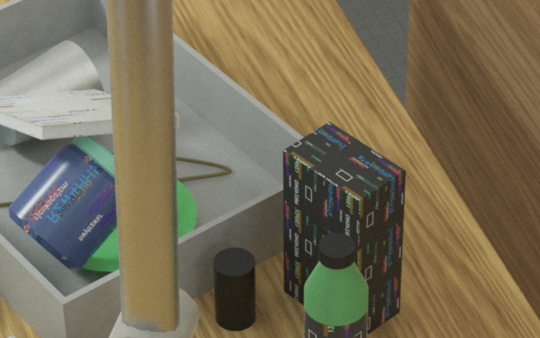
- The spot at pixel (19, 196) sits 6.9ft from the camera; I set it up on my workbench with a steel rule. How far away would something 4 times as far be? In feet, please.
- Going by the figure you gave, it's 27.6ft.
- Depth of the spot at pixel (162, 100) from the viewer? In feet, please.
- Depth: 5.6ft.
